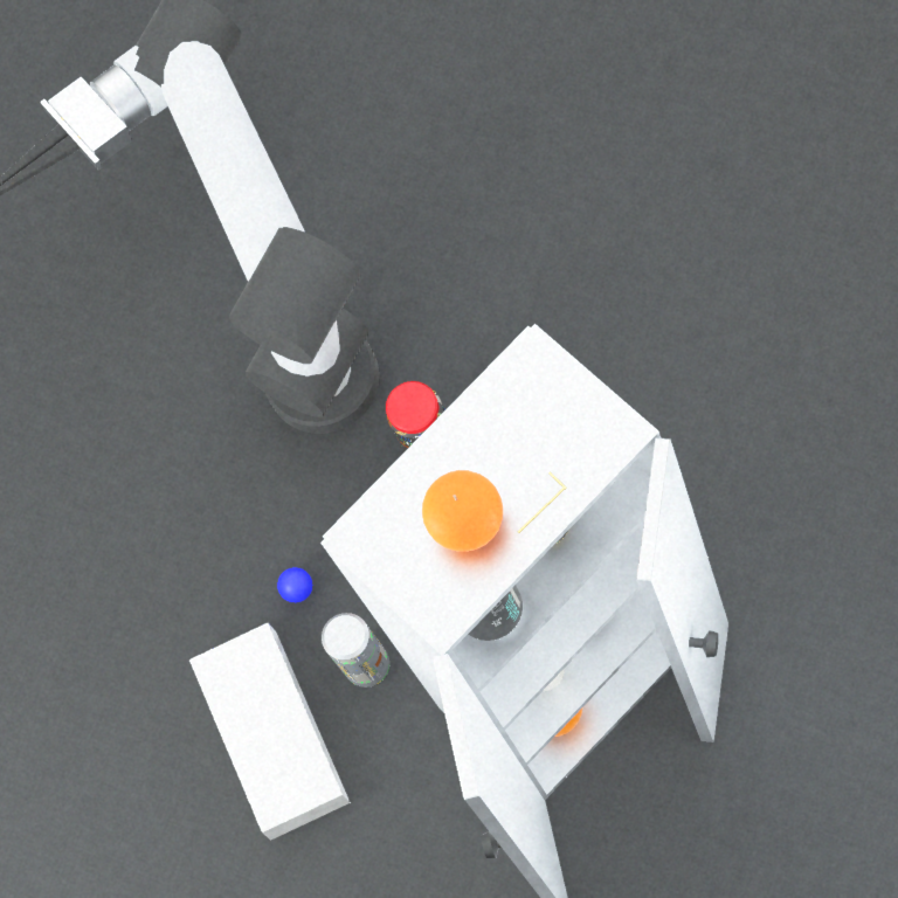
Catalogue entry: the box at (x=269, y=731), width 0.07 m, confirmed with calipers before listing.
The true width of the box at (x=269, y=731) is 0.07 m.
